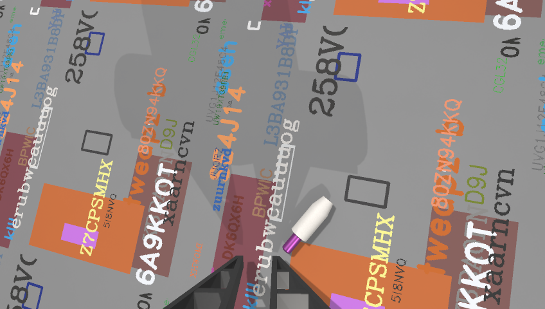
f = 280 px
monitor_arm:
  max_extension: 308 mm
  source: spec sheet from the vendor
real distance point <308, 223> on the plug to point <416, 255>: 56 mm
